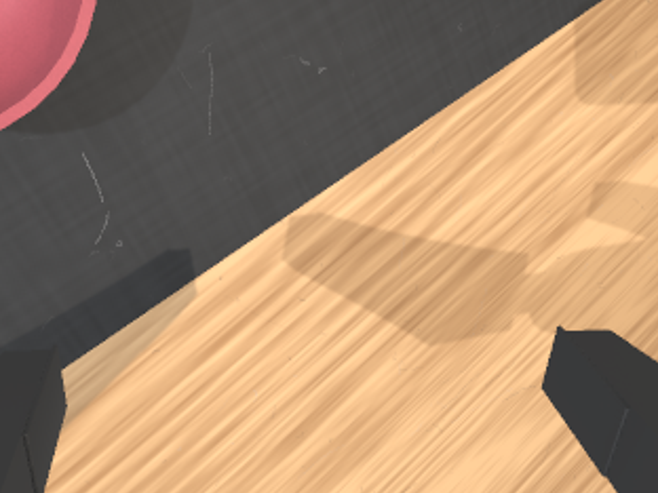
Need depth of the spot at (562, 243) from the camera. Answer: 27.1 cm
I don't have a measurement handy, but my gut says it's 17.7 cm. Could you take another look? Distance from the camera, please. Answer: 27.1 cm
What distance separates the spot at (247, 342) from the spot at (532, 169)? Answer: 13.3 cm
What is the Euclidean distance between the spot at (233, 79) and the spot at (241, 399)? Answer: 10.7 cm
